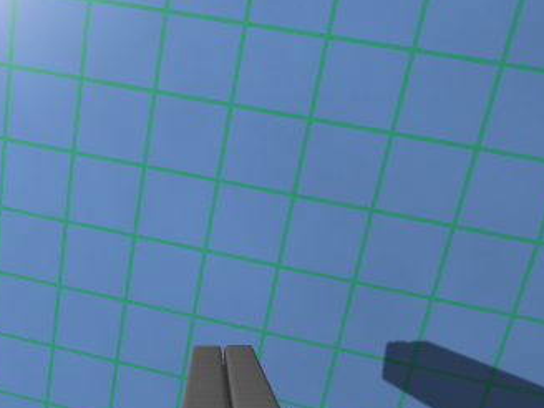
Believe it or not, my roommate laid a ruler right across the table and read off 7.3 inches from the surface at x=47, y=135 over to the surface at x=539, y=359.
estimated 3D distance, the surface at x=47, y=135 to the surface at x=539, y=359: 7.3 inches
